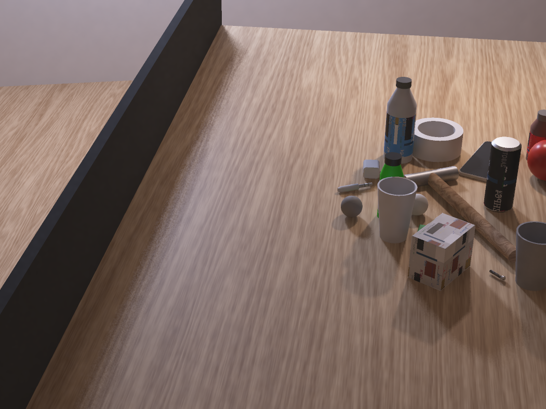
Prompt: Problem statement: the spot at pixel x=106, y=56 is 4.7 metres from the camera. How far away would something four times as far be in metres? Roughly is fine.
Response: 18.8 metres.

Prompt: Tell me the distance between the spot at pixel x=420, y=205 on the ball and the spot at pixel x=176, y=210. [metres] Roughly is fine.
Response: 0.4 metres.

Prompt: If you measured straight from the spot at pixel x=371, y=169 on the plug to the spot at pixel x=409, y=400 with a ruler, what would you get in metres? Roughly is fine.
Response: 0.7 metres.

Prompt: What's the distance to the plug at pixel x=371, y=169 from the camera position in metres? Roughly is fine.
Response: 2 metres.

